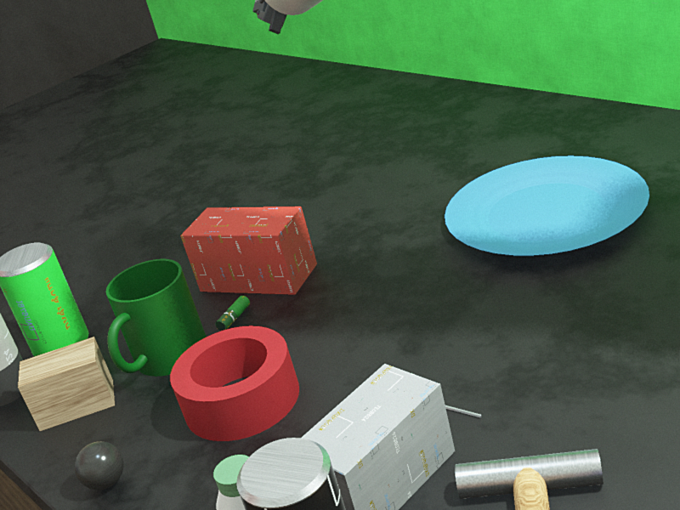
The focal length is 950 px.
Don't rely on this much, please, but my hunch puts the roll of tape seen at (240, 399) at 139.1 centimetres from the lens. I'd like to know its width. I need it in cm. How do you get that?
Distance ≈ 88.8 cm
Edges: (178, 403), (293, 364)
Apparent size = √((293 - 178)² + (403 - 364)²) = 121 px
Real size = distance · apparent size / focal length = 88.8 · 121 / 950 = 11.3 cm
